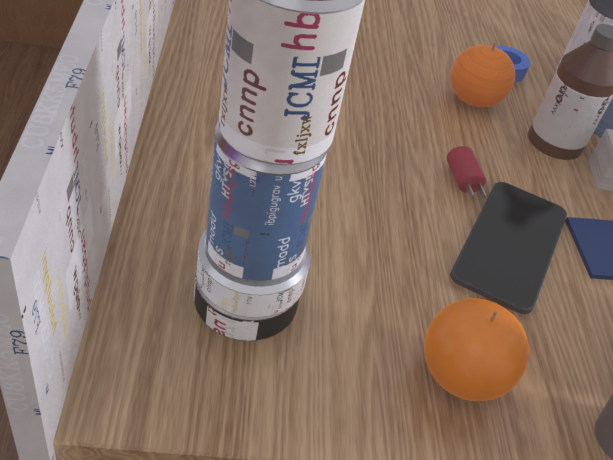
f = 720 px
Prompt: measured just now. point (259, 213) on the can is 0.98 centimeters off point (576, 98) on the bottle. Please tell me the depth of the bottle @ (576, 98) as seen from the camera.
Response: 75.5 centimeters

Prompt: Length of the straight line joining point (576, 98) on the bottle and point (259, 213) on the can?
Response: About 44.2 centimeters, going by the photo. Is 0.98 centimeters a typo?

